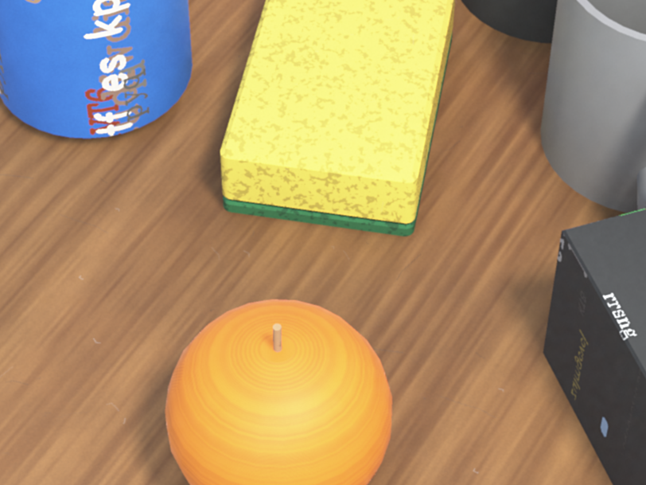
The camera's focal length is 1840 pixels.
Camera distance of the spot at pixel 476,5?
About 71.6 cm.
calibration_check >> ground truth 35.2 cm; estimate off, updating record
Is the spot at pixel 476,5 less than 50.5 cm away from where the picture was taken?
Yes.
